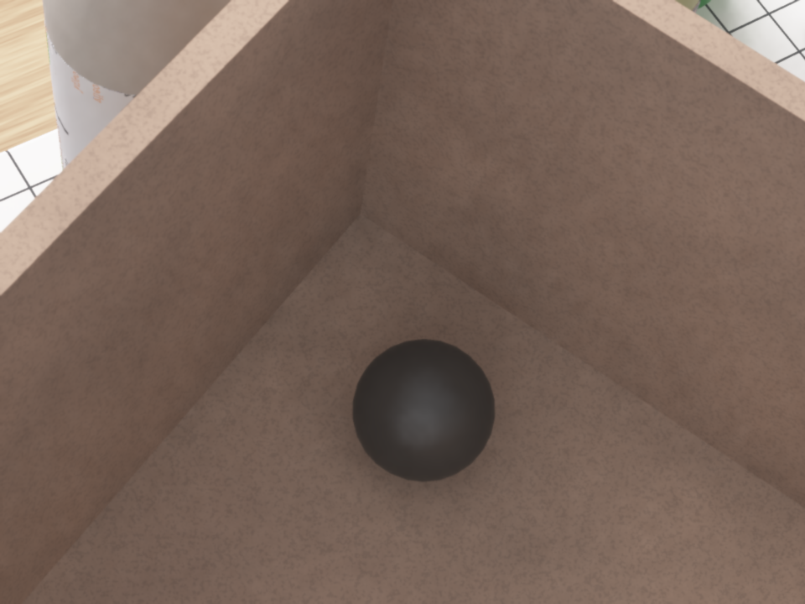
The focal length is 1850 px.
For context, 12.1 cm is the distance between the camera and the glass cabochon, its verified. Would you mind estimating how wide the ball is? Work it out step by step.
Depth ≈ 54.6 cm
Opposite edges: (352, 410), (494, 410)
Size in pixels = 494 - 352 = 142 px
True size = depth × size in pixels / focal length = 54.6 × 142 / 1850 = 4.2 cm
